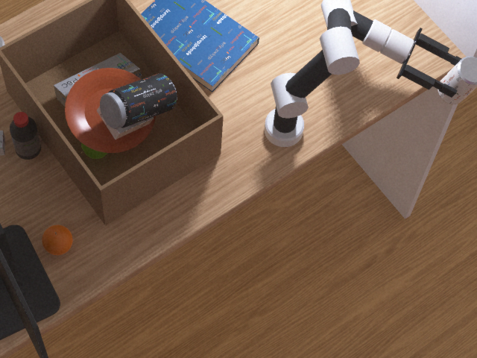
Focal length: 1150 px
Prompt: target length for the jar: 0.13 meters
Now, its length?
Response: It's about 0.16 meters long.

